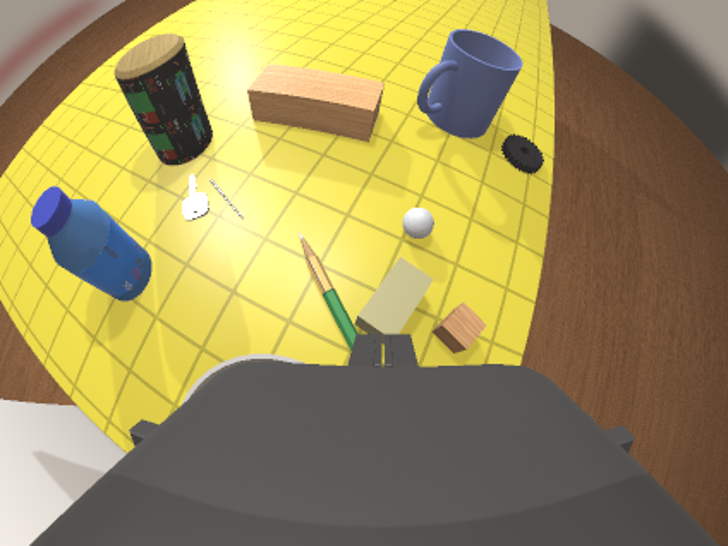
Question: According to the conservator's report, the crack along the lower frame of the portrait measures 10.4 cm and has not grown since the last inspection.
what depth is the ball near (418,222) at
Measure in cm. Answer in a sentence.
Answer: The ball near (418,222) is at a depth of 24.5 cm.

